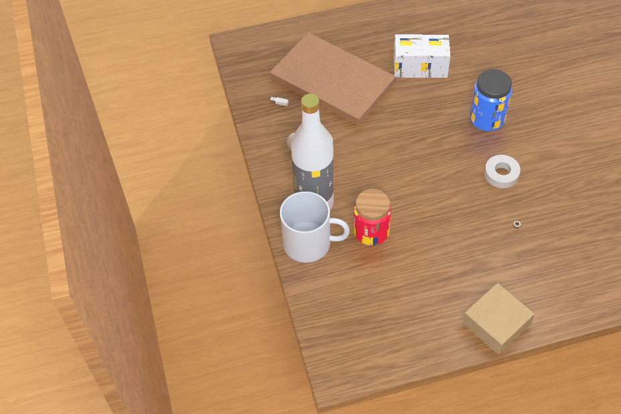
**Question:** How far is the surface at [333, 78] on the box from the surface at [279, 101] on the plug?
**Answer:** 0.4 feet

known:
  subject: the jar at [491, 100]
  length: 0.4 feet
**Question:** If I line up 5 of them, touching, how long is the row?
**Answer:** 2 feet

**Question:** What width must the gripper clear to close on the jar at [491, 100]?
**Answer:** 0.2 feet

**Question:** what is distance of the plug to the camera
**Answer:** 6.3 feet

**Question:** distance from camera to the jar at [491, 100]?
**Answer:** 6 feet

